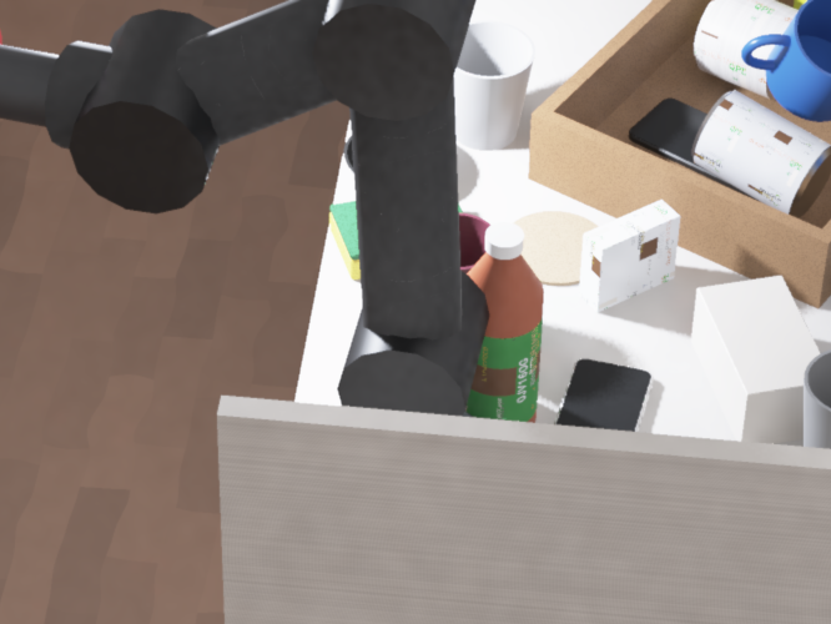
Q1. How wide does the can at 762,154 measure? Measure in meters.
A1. around 0.07 meters

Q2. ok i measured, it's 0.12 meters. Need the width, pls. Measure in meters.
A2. 0.12 meters

